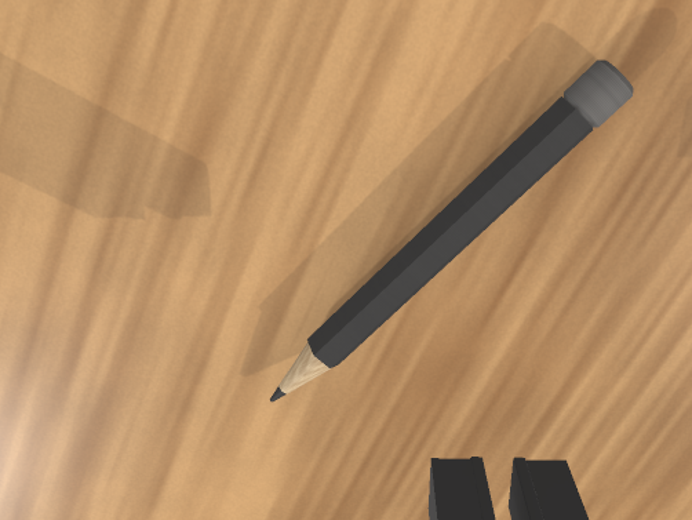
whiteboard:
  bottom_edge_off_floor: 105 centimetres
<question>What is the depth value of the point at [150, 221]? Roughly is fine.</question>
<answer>Approx. 16 centimetres.</answer>
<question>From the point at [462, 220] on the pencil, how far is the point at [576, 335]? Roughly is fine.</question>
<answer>Approx. 5 centimetres.</answer>
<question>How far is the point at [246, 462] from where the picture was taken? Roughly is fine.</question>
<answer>Approx. 19 centimetres.</answer>
